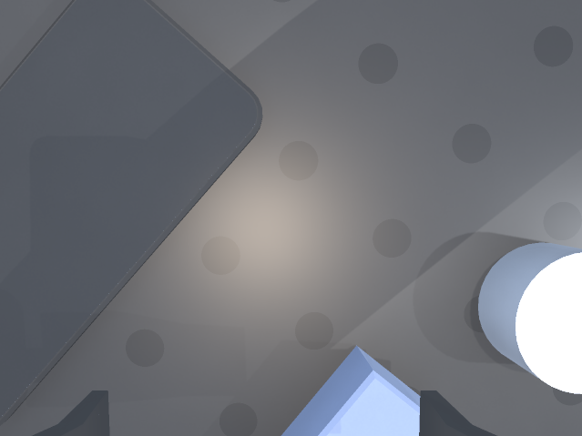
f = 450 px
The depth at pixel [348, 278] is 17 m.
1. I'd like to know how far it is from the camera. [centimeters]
It looks closer to 17 cm, so I'd double-check that 17 m.
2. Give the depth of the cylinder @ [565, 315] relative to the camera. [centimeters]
15 cm
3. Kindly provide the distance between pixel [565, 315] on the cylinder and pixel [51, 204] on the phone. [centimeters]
17 cm
